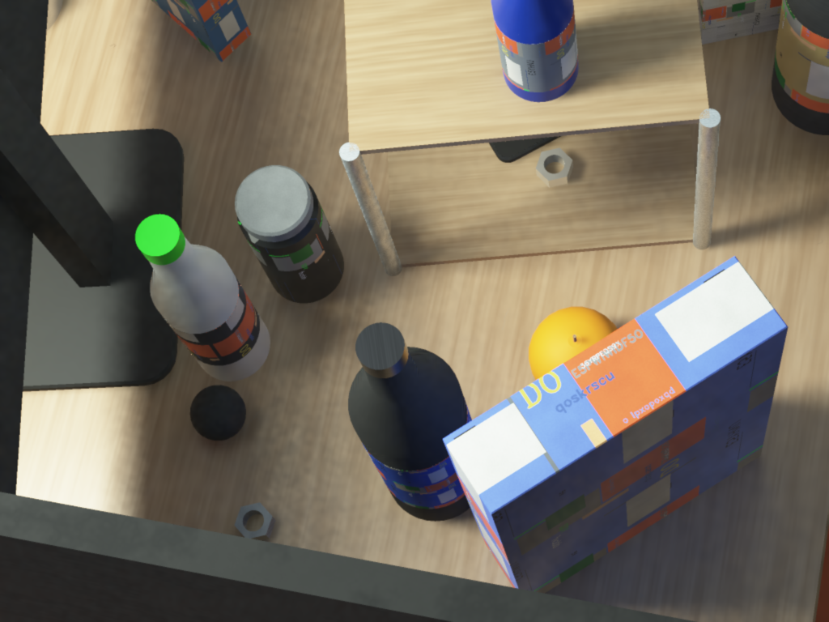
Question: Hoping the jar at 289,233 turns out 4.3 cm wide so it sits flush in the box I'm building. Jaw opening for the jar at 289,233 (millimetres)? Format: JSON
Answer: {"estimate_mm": 59}

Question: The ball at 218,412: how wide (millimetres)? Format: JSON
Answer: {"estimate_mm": 41}

